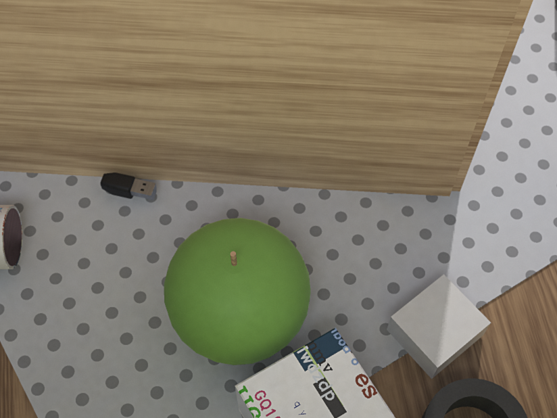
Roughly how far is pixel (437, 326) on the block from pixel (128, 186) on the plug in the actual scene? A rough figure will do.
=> 18 centimeters
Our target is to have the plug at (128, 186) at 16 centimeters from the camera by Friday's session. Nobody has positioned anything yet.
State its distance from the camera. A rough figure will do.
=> 46 centimeters
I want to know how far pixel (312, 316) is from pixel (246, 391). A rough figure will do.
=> 7 centimeters
